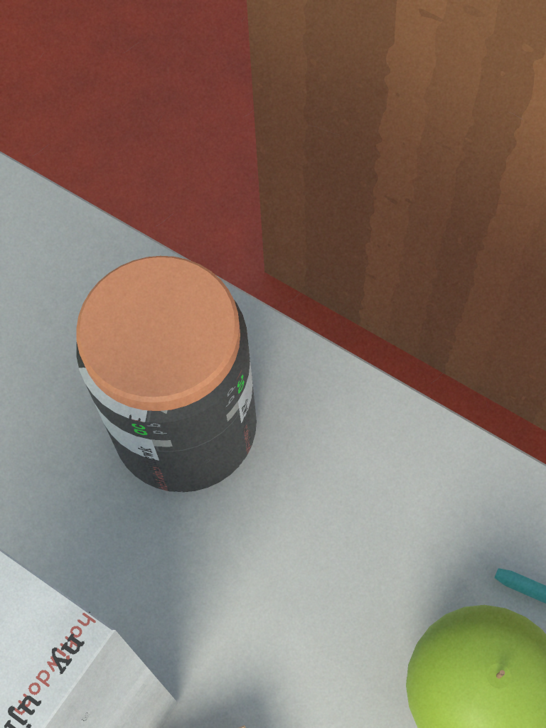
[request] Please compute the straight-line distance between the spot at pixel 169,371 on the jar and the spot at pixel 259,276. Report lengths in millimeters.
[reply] 1052 millimetres.
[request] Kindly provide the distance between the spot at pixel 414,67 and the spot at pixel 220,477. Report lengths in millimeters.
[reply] 527 millimetres.
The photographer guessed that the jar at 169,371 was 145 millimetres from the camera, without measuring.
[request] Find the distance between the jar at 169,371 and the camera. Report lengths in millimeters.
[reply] 518 millimetres.
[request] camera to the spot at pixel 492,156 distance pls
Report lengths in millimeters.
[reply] 1038 millimetres.
